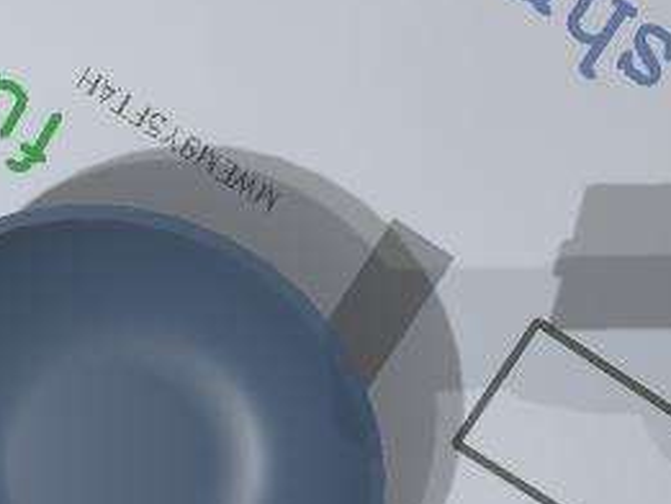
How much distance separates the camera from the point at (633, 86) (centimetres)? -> 26.2
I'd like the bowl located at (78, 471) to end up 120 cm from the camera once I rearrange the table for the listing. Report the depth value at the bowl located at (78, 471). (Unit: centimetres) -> 24.6
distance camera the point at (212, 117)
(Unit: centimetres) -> 25
